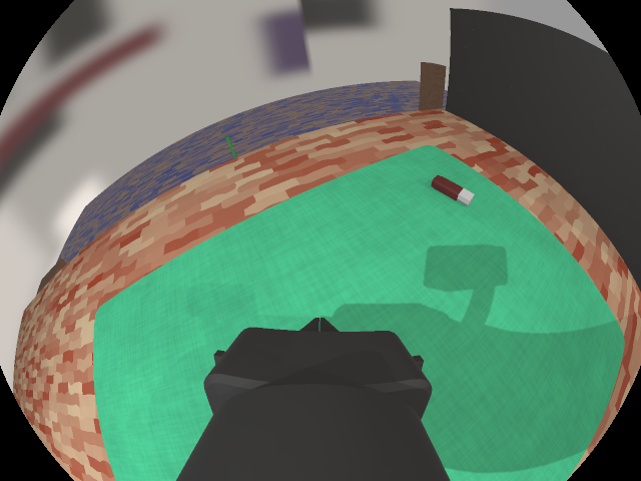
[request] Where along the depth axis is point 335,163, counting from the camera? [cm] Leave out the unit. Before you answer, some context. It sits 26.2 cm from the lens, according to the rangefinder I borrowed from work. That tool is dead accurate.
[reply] 26.2
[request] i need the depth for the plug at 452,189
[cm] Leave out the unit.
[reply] 19
